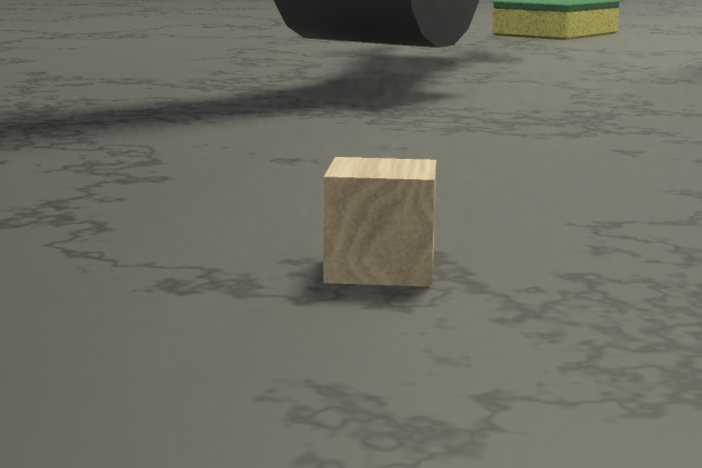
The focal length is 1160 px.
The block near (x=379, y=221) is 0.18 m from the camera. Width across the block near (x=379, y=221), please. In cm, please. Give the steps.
Depth ~ 18.0 cm (given)
Endpoints: (323, 220), (434, 223)
Apparent size = sqrt((434 - 323)**2 + (223 - 220)**2) = 111 px
True size = depth * apparent size / focal length = 18.0 * 111 / 1160 = 1.7 cm
